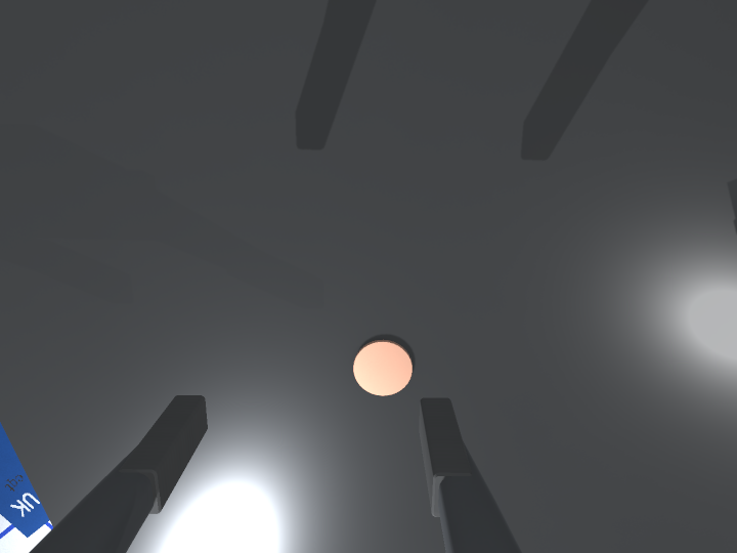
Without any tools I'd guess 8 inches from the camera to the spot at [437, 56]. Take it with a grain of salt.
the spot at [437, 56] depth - 7.1 inches
